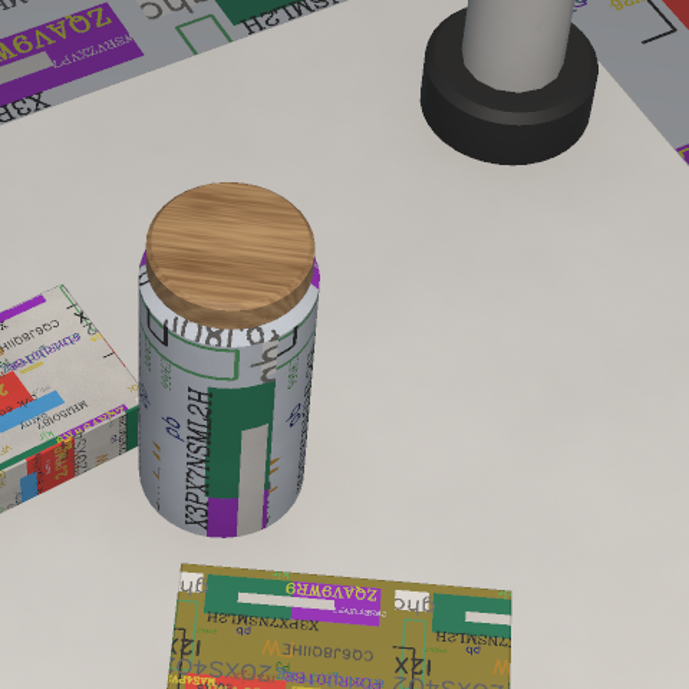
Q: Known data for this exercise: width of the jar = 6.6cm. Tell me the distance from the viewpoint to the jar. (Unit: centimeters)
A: 96 cm
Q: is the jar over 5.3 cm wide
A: Yes
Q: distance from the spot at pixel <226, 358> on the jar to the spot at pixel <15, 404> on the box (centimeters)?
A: 13.7 cm
